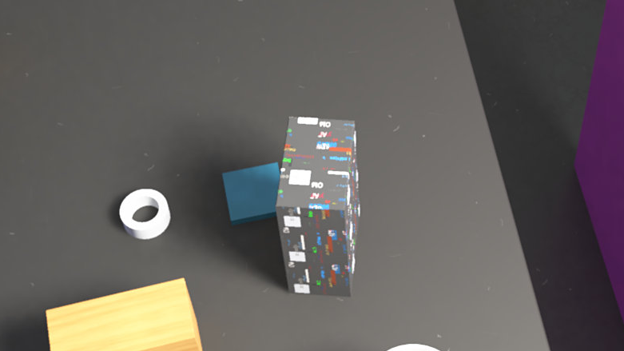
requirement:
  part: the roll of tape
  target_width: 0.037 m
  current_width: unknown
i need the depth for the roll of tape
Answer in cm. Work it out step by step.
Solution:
True size ≈ 4.6 cm
Endpoints: (123, 221), (167, 206)
Apparent size = √((167 − 123)² + (221 − 206)²) = 46 px
Focal length ≈ 1290 px
Depth = focal length × true size ÷ apparent size = 1290 × 4.6 ÷ 46 = 129.0 cm
